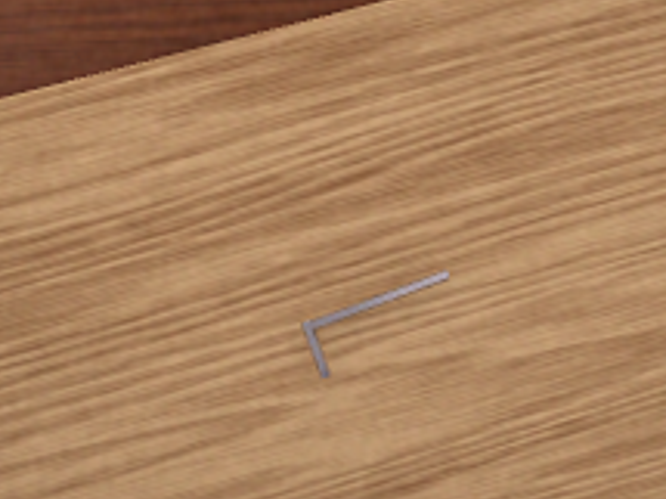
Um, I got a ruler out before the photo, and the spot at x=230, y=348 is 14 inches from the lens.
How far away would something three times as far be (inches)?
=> That would be 42 inches.
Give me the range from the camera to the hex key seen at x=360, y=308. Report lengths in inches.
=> It's 13.9 inches away.
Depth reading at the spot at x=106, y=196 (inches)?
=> That's 14.2 inches.
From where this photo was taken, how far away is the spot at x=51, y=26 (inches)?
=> That's 14.5 inches.
